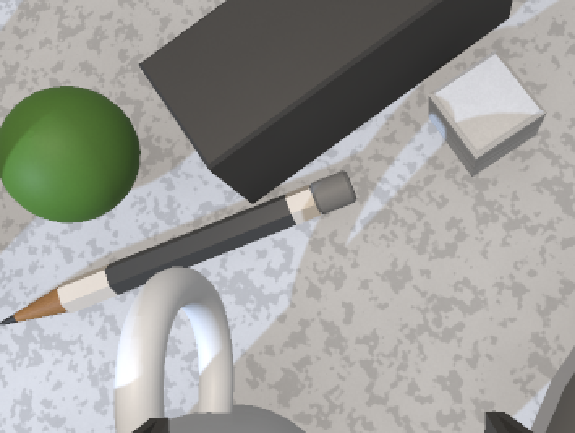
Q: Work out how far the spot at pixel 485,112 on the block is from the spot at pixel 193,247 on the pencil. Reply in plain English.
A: A straight line from the spot at pixel 485,112 on the block to the spot at pixel 193,247 on the pencil would be 3.8 in long.
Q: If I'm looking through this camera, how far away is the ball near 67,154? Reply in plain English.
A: The ball near 67,154 is at a depth of 7.7 in.
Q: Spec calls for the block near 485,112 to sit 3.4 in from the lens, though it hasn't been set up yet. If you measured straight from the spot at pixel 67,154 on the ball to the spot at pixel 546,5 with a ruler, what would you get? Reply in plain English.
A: Between the spot at pixel 67,154 on the ball and the spot at pixel 546,5, the distance is 6.2 in.
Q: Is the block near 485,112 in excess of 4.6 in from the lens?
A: Yes.
